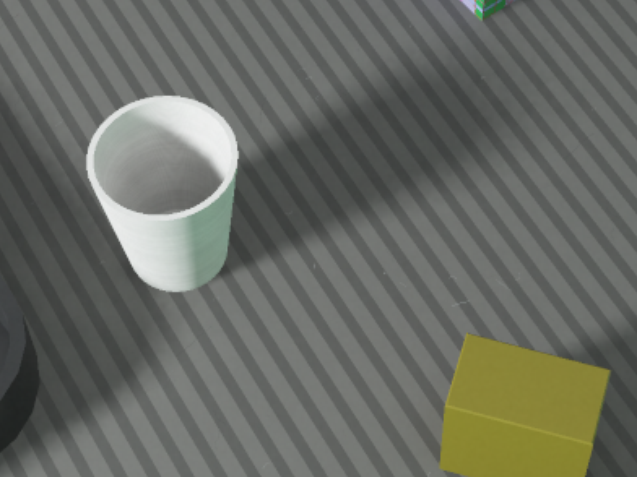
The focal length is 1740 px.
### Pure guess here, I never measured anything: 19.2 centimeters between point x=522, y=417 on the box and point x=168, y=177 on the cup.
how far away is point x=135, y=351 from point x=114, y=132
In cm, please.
About 10.6 centimeters, straight-line.

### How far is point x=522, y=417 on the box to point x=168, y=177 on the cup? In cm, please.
Roughly 22.3 centimeters in a straight line.

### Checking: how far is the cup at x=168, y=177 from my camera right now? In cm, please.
The cup at x=168, y=177 sits about 85.3 centimeters away.

